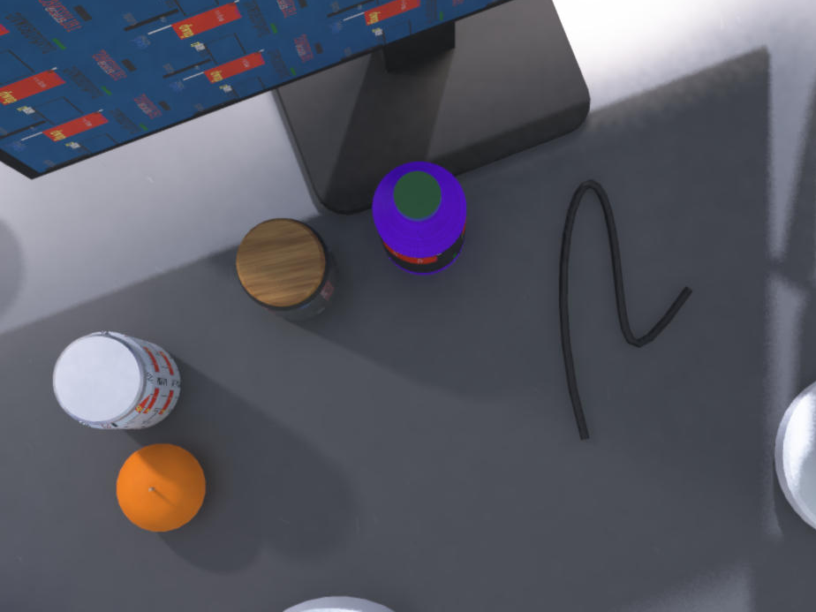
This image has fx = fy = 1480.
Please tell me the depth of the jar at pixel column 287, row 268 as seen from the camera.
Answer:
994mm
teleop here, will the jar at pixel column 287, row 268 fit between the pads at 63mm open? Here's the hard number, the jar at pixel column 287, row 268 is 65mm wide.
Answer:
no
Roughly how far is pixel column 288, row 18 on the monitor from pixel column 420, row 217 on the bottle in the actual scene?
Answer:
157mm
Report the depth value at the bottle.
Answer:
962mm
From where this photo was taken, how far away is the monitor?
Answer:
896mm
